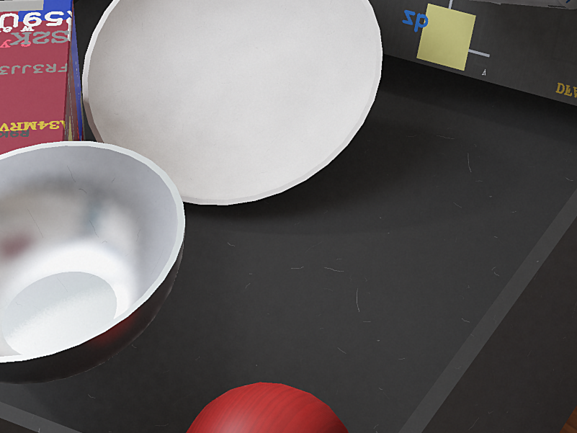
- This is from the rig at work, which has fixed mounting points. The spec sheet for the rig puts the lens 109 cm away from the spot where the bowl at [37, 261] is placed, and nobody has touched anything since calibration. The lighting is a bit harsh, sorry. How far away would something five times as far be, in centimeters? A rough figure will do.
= 545
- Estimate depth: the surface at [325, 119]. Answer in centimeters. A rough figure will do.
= 129
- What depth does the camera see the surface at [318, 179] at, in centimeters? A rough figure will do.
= 129
